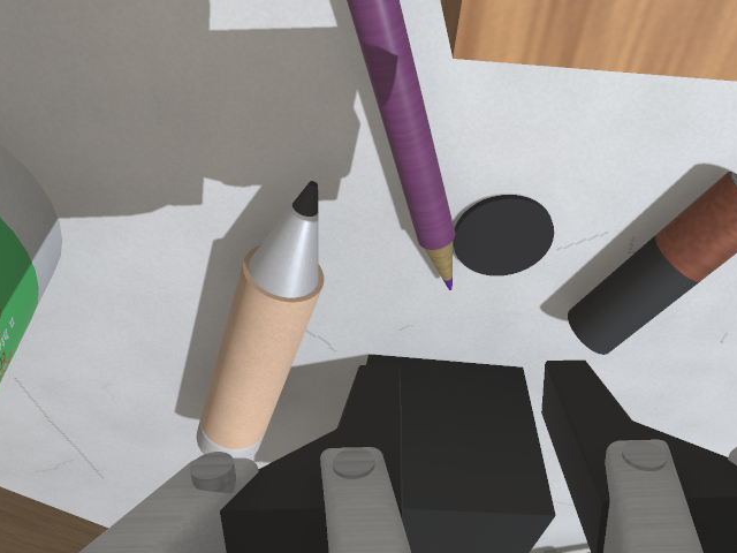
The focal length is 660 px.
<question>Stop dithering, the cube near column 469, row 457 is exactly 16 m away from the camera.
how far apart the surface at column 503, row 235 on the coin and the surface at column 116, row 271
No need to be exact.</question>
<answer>9 cm</answer>
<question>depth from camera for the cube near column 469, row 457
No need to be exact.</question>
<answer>I think there's been a mix-up: it looks like 16 cm, not 16 m.</answer>
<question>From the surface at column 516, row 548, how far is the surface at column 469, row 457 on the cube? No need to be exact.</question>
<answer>3 cm</answer>
